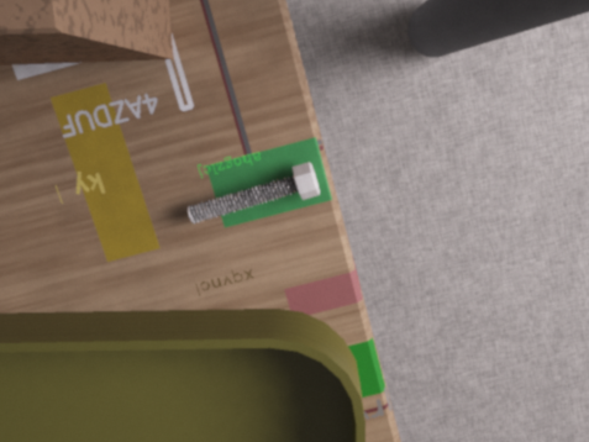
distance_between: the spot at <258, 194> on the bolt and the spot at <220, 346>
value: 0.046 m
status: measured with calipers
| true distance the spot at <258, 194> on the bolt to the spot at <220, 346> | 0.046 m |
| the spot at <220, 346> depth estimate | 0.172 m |
